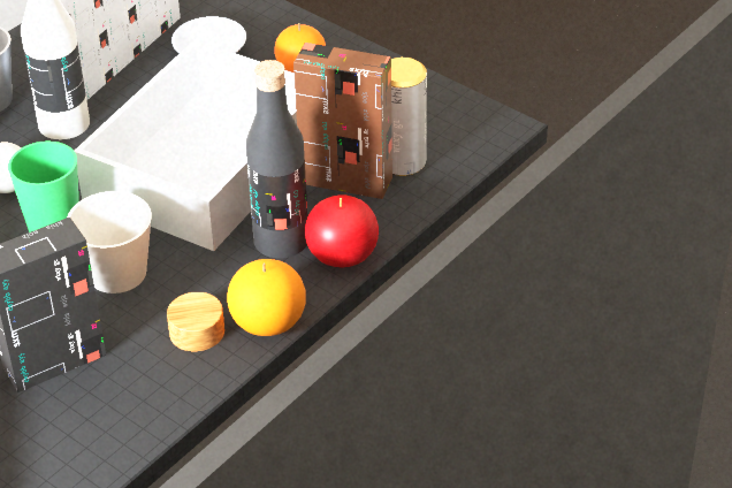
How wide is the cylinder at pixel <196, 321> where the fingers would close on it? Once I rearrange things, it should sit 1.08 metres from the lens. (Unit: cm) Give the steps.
Depth: about 168.0 cm
Endpoints: (168, 321), (223, 321)
Size in the image = 223 - 168 = 55 px
Focal length: about 1670 px
Physical size = depth * size in the image / focal length = 168.0 * 55 / 1670 = 5.5 cm
